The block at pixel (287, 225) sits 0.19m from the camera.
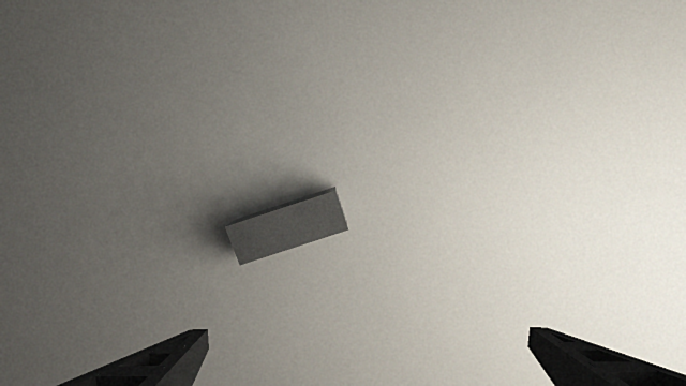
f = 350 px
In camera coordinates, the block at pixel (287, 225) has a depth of 0.19m.
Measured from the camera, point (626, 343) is 0.225m away.
